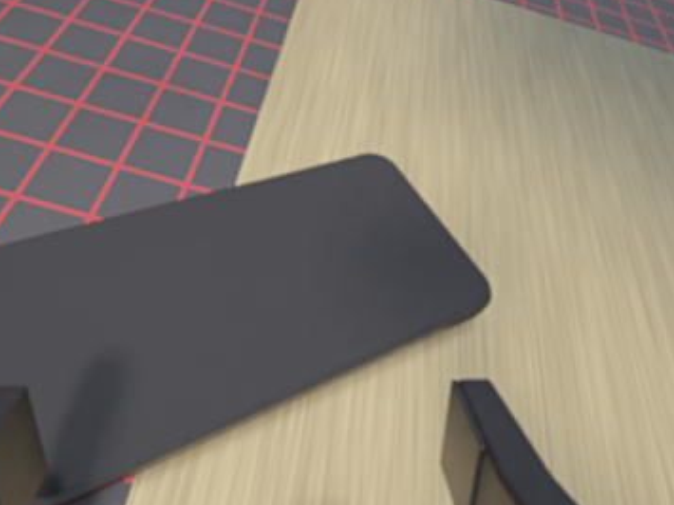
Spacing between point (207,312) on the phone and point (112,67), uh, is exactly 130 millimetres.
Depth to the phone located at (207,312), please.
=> 164 millimetres
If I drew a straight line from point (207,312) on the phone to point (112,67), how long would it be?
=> 130 millimetres
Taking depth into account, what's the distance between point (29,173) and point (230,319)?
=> 92 millimetres
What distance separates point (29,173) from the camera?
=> 185 millimetres
